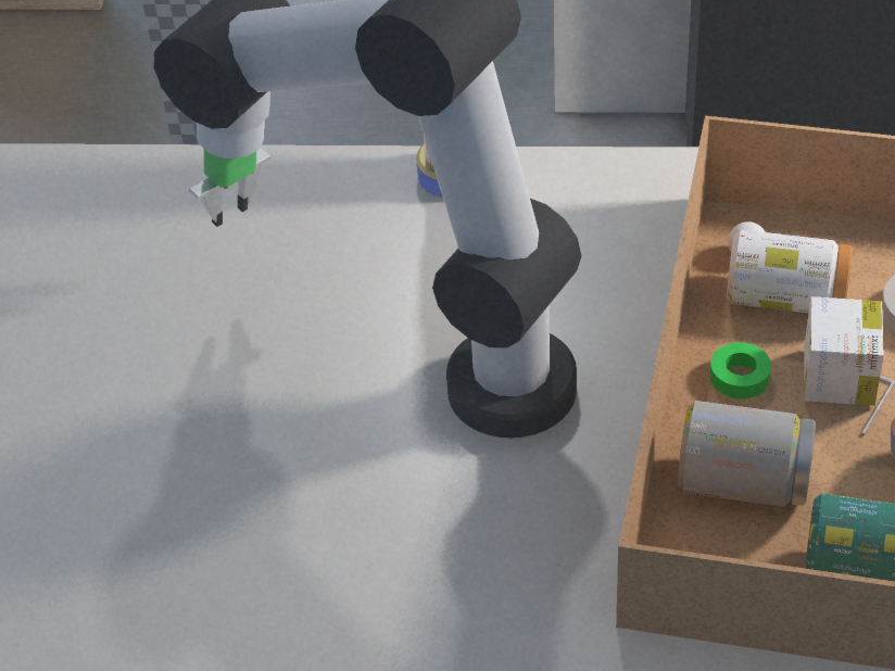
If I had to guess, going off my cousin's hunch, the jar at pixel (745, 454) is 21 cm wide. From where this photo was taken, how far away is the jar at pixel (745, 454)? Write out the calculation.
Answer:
Real span ≈ 12.0 cm
Edge pixels: (681, 445), (810, 463)
Span in pixels = sqrt((810 - 681)^2 + (463 - 445)^2) = 130 px
Focal length ≈ 1770 px
Depth = focal length * real span / span in pixels = 1770 * 12.0 / 130 = 163.4 cm
